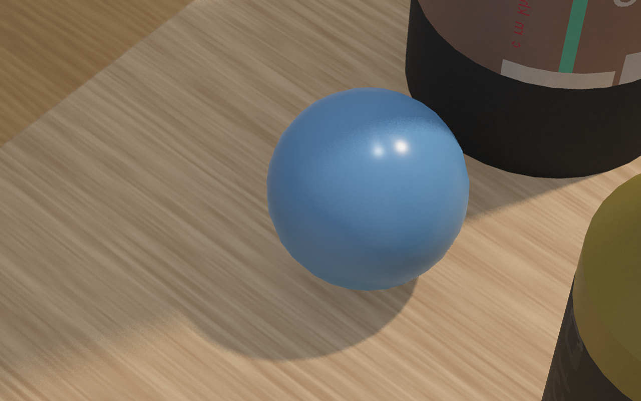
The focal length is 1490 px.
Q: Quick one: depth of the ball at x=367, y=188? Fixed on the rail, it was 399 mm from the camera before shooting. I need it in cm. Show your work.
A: Depth = 39.9 cm (from the question)
No estimate is needed, so the answer is 39.9 cm.
